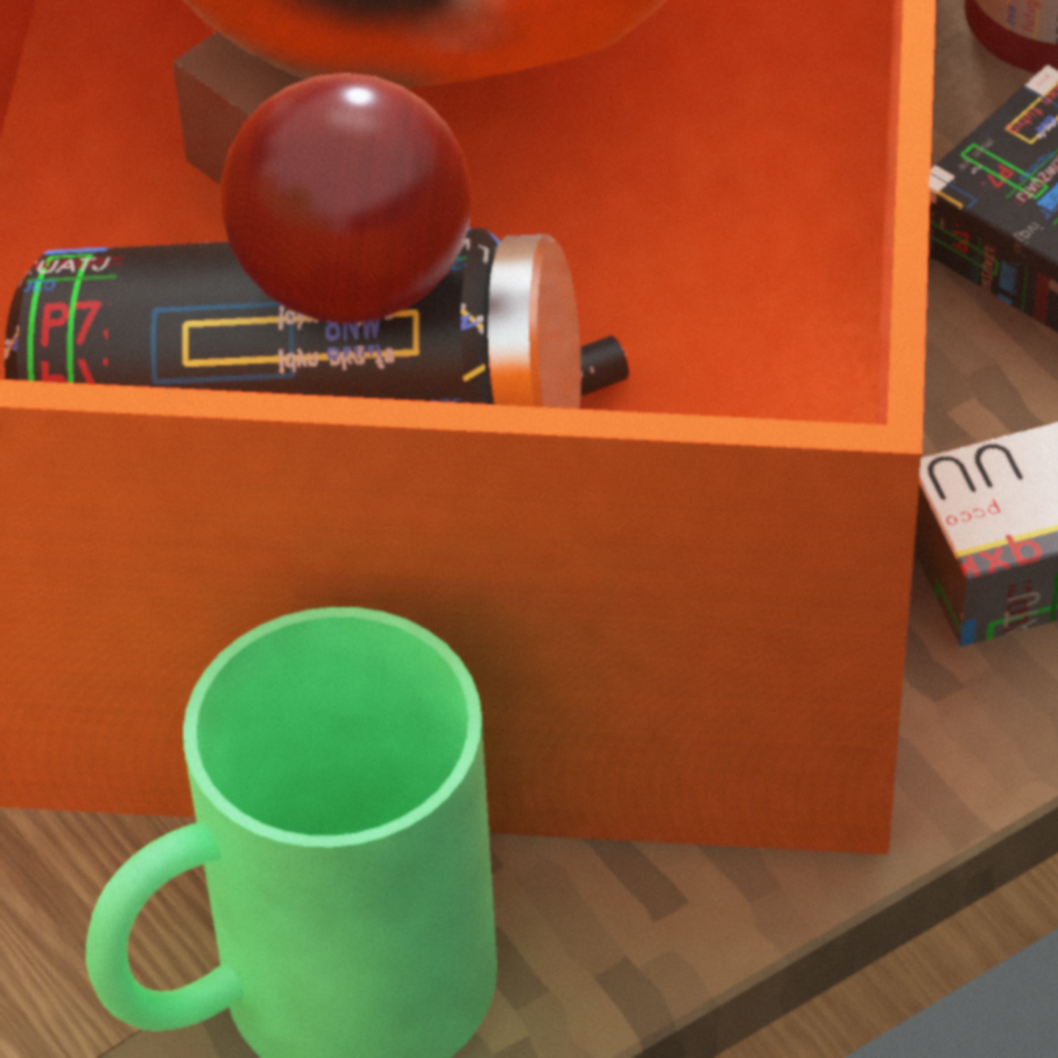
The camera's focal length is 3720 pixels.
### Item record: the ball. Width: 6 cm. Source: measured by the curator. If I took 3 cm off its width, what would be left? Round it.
3 cm

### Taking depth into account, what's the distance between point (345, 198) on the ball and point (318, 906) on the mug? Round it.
Roughly 17 cm

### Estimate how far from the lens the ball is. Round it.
Roughly 89 cm

